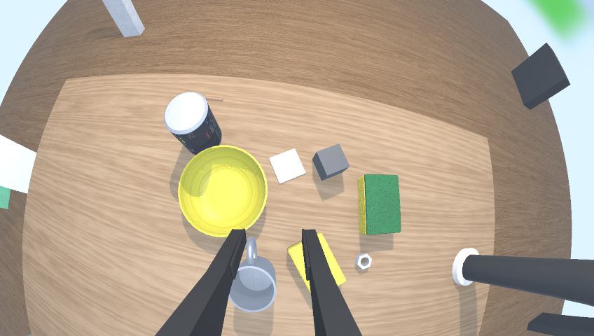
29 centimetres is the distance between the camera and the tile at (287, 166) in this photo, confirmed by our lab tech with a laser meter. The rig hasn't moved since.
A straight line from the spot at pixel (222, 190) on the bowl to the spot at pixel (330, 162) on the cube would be 14 centimetres long.
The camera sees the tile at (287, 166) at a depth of 29 centimetres.
